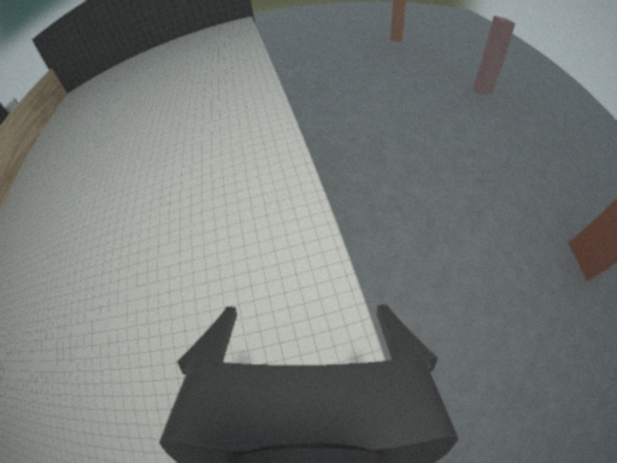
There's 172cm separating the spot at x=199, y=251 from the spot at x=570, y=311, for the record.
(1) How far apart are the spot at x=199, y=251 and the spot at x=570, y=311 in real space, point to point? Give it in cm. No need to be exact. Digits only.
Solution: 172
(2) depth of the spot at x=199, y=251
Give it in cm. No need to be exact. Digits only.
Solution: 36
